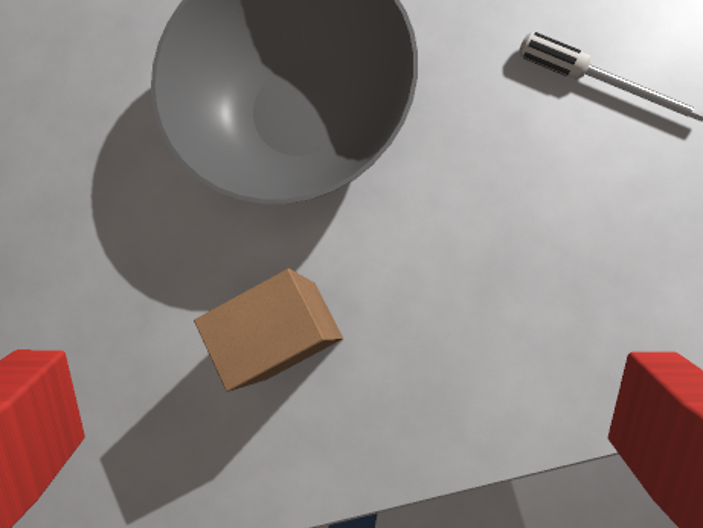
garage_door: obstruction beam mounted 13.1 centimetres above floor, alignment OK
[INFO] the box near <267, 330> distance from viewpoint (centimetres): 27.7
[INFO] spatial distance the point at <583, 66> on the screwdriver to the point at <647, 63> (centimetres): 5.3
